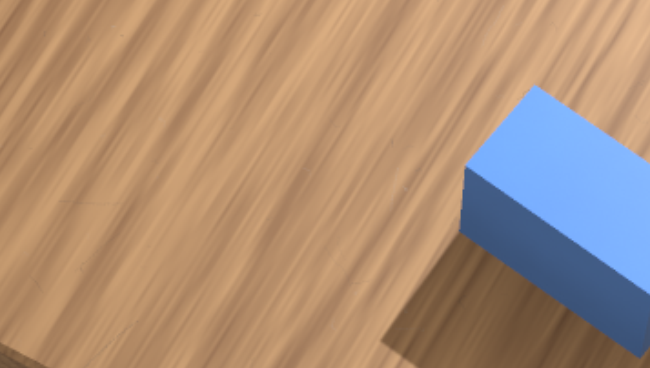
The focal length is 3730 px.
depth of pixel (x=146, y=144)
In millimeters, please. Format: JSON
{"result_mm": 1098}
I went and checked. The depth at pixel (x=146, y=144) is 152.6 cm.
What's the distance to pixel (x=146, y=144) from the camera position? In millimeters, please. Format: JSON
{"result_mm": 1526}
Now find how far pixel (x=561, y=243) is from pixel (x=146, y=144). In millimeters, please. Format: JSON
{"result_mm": 185}
